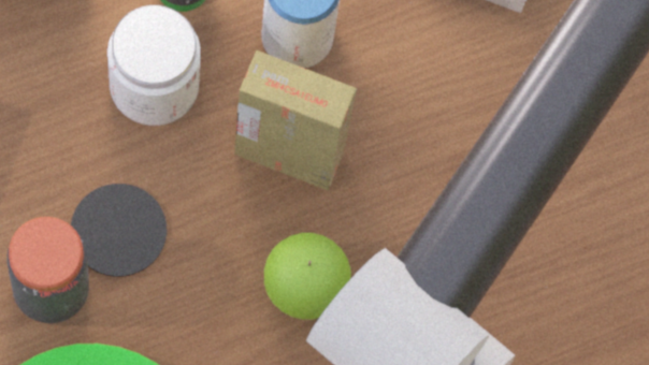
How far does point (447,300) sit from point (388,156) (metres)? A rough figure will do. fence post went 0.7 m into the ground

~0.6 m.

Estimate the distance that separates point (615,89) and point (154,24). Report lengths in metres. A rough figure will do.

~0.6 m.

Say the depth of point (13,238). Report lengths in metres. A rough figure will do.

~2.3 m.

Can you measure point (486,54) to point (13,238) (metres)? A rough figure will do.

~0.5 m.

